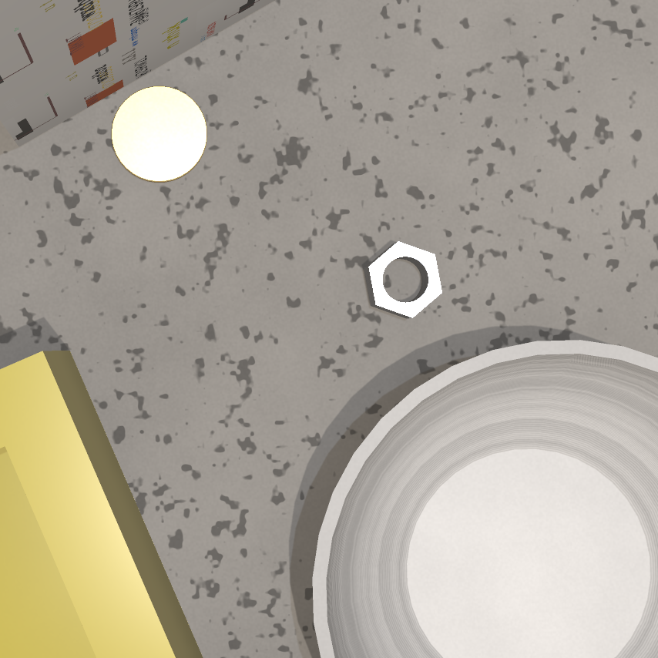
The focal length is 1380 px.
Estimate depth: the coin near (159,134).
The coin near (159,134) is at a depth of 33 centimetres.
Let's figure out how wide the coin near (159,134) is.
The physical width of the coin near (159,134) comes out to 2 centimetres.
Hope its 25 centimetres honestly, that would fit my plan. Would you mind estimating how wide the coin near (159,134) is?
The coin near (159,134) measures 2 centimetres across.
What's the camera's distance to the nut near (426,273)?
The range from the camera to the nut near (426,273) is 33 centimetres.
